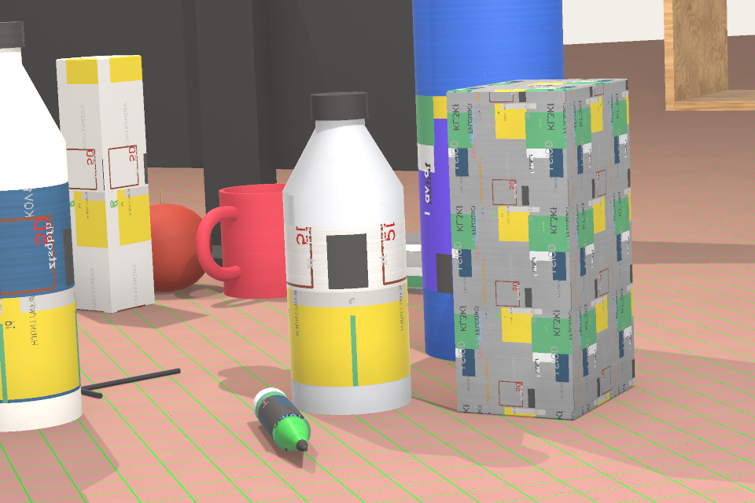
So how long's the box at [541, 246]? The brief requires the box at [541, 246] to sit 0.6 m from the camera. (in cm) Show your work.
Distance from the camera ≈ 102.7 cm
Opposite edges: (537, 79), (544, 417)
Size in pixels = √((544 − 537)² + (417 − 79)²) = 338 px
Focal length ≈ 2010 px
Physical size = distance from the camera × size in pixels ÷ focal length = 102.7 × 338 ÷ 2010 = 17.3 cm
